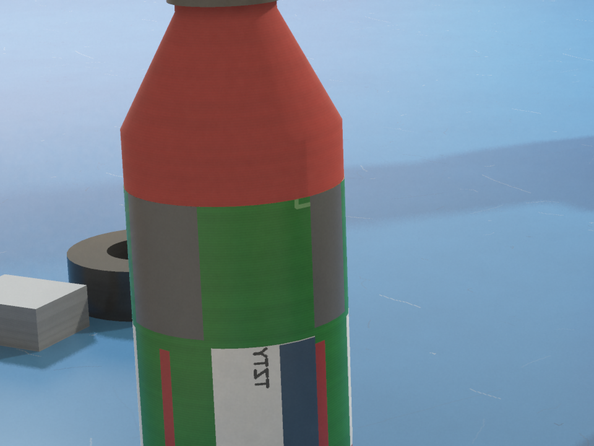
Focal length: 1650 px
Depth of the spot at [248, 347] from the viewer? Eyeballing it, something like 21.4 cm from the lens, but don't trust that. approximately 41.2 cm
